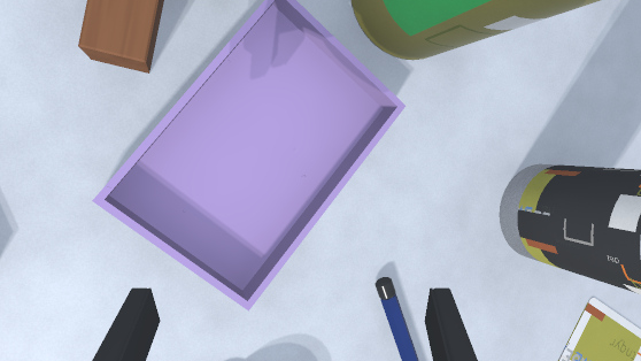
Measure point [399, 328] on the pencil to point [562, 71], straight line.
Roughly 17.5 cm in a straight line.
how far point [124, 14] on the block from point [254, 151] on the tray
That's roughly 8 cm.
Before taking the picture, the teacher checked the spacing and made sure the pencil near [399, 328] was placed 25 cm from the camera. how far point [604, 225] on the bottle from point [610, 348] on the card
I get 14.6 cm.
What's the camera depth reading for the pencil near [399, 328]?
It's 25 cm away.
